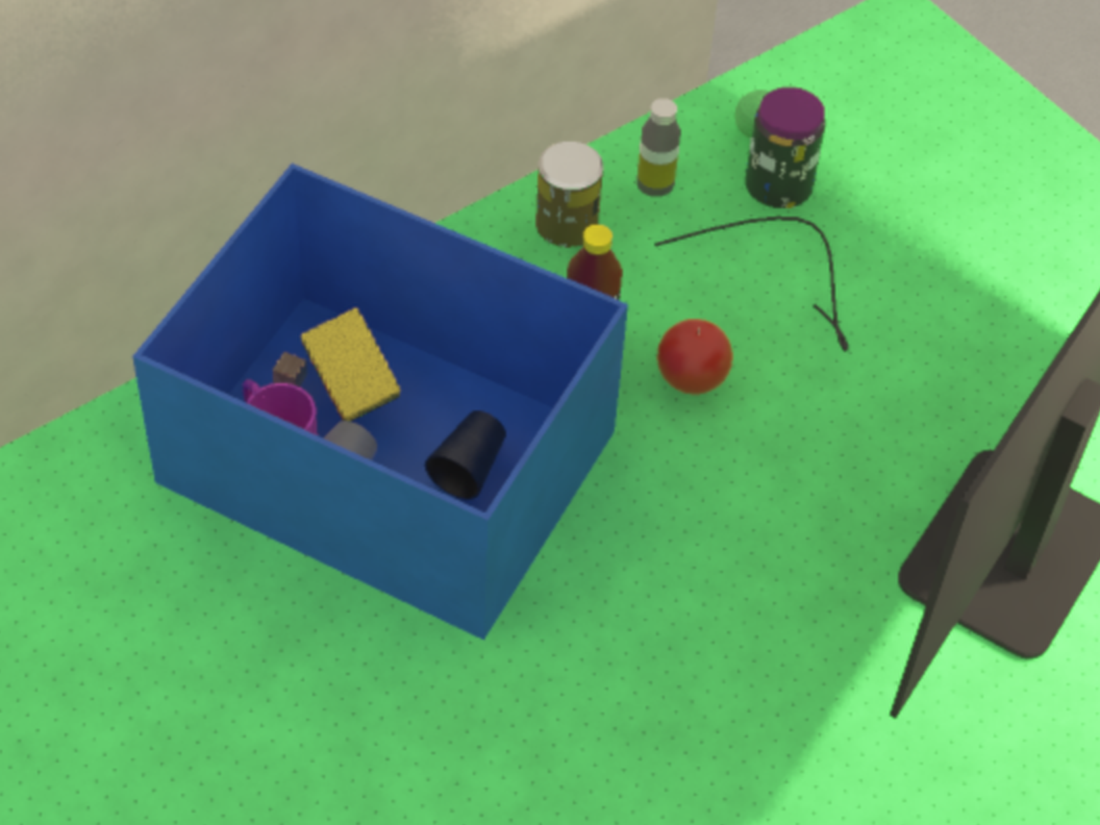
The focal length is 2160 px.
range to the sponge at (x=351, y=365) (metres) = 2.3
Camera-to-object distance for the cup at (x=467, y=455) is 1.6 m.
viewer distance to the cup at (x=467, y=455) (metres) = 1.6
